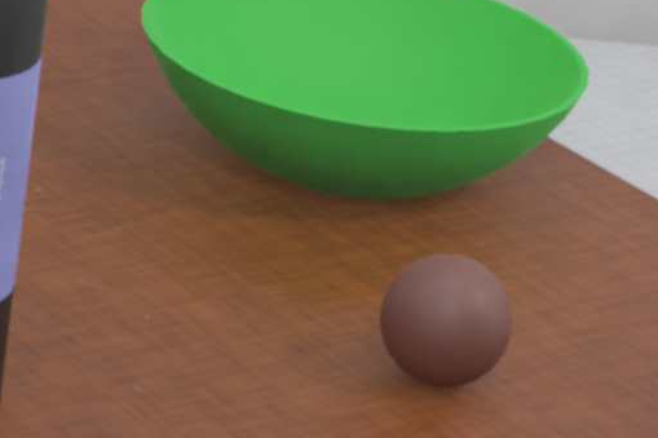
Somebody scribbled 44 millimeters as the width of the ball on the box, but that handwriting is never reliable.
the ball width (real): 42 millimeters
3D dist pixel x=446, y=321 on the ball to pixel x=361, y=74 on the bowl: 256 millimeters
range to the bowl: 1234 millimeters
